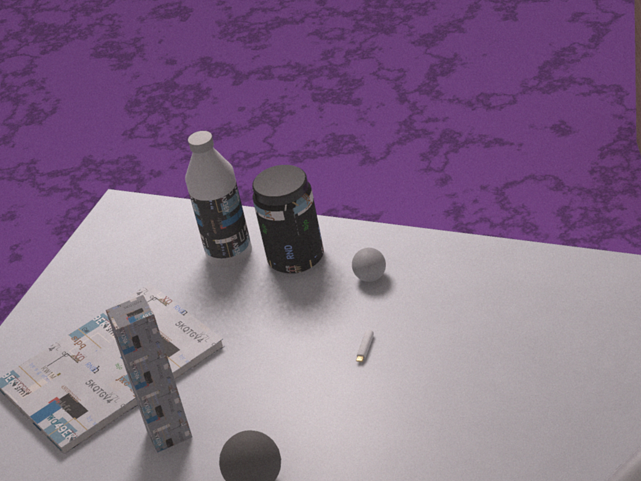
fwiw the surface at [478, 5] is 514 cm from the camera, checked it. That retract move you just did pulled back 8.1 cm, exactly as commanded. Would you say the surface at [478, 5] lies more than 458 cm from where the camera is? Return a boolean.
true
